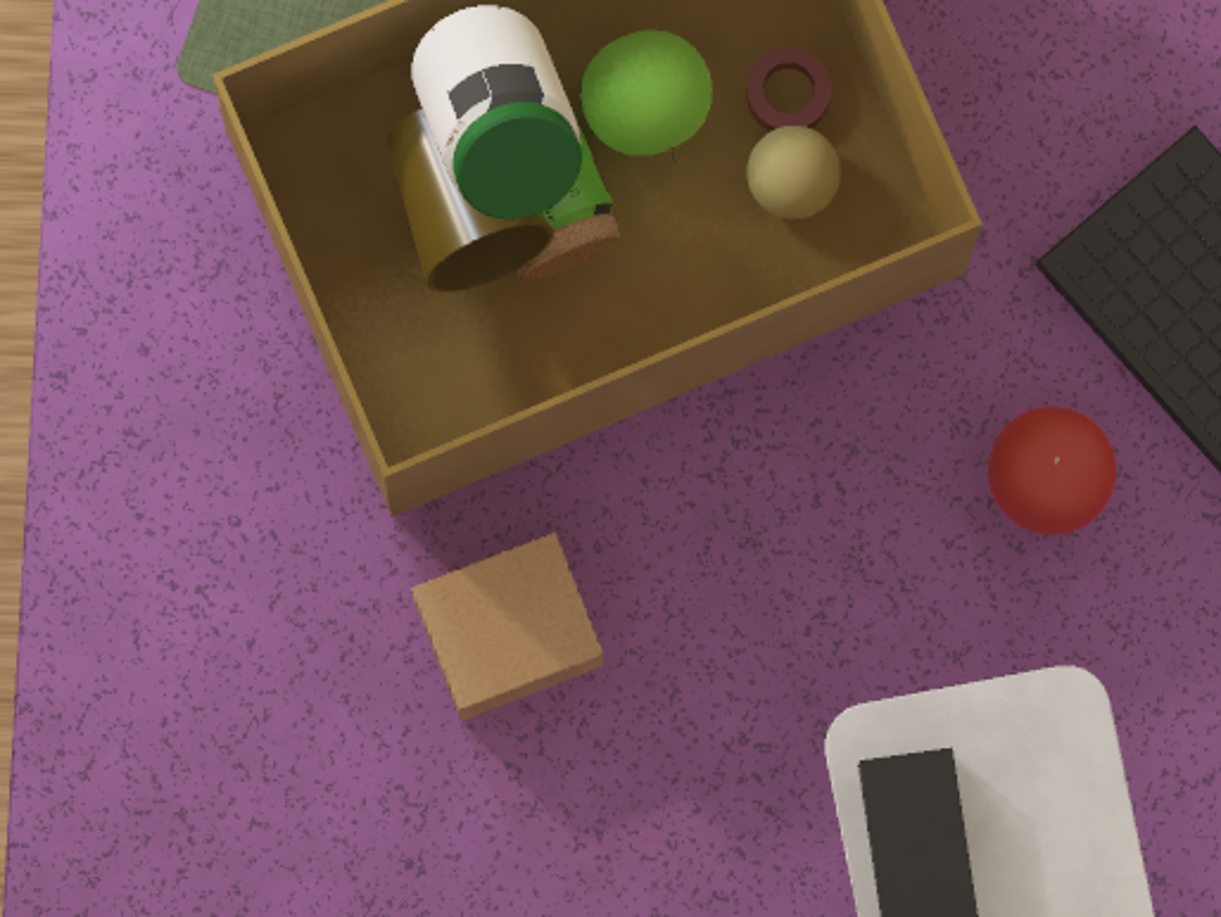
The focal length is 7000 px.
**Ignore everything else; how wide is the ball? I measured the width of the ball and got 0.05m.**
0.05m

